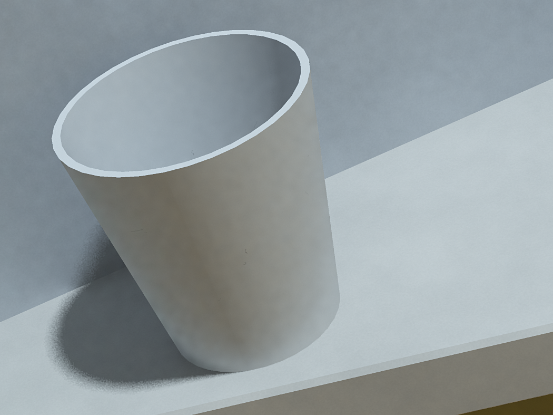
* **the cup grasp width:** 3 inches
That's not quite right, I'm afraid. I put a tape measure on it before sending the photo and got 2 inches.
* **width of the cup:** 2 inches
